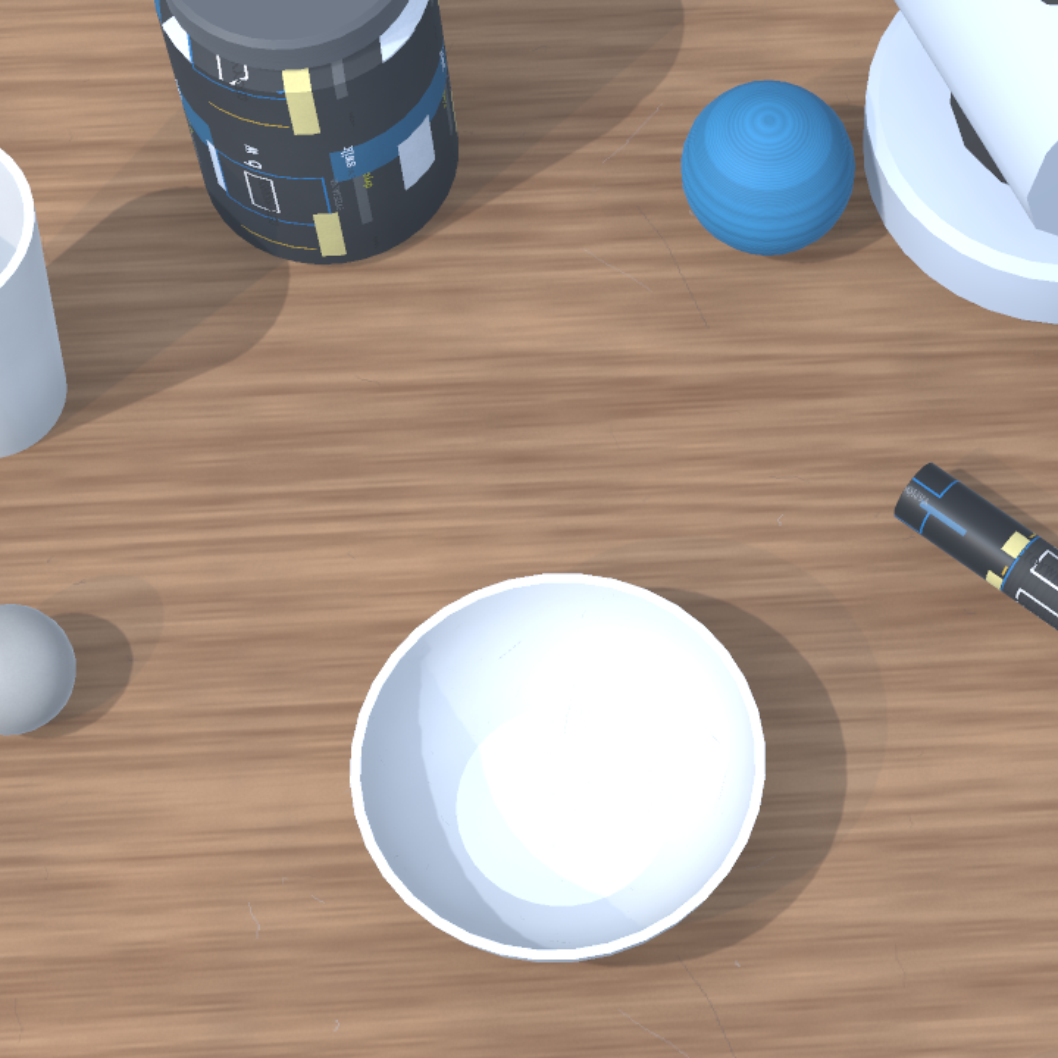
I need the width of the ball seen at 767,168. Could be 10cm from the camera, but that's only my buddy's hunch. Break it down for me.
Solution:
Distance from the camera ≈ 105.7 cm
Edge pixels: (690, 206), (844, 129)
Size in pixels = √((844 − 690)² + (206 − 129)²) = 172 px
Focal length ≈ 3290 px
True size = distance from the camera × size in pixels ÷ focal length = 105.7 × 172 ÷ 3290 = 5.5 cm
